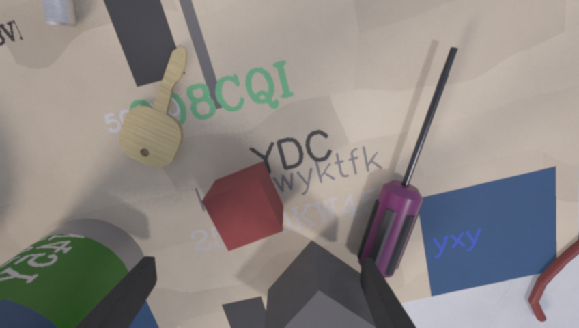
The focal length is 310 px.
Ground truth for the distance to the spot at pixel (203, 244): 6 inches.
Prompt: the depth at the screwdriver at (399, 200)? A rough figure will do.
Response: about 5 inches

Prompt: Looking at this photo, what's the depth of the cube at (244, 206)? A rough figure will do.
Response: about 5 inches

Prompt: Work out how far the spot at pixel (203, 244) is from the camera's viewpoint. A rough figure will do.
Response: 6 inches

